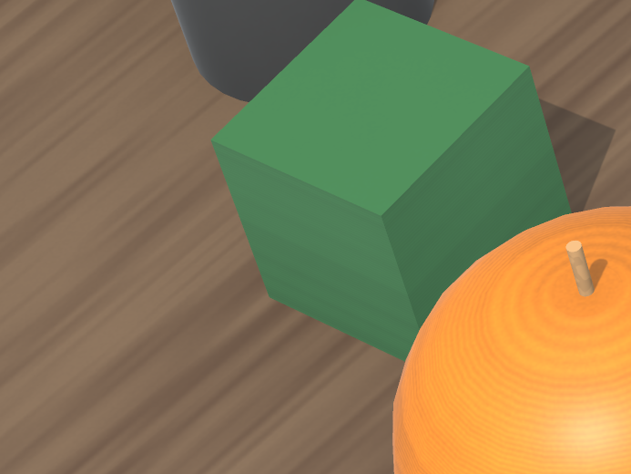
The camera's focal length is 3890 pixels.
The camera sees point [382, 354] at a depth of 71.9 cm.
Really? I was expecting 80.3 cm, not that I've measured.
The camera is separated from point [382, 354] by 71.9 cm.
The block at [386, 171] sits 69.1 cm from the camera.
